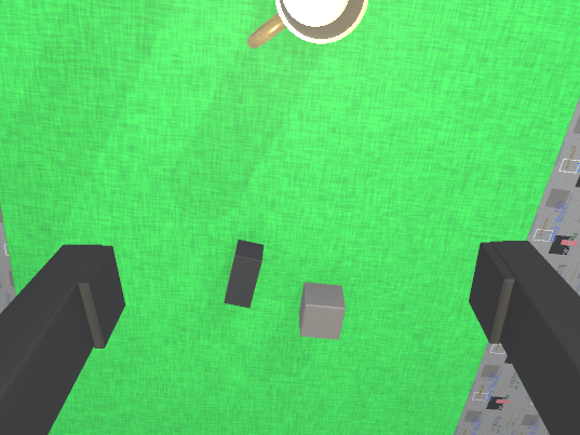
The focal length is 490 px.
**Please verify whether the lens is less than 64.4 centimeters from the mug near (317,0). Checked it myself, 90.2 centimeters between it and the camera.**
no

